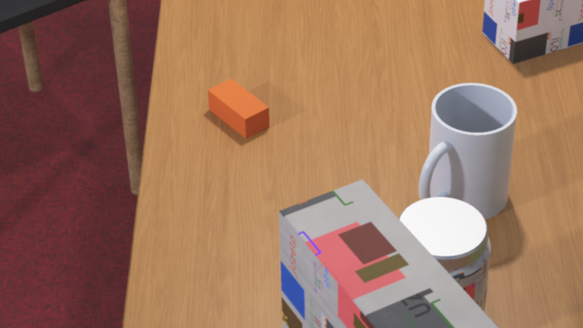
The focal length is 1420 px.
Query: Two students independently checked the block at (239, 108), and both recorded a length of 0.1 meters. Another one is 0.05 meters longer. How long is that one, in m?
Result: 0.15
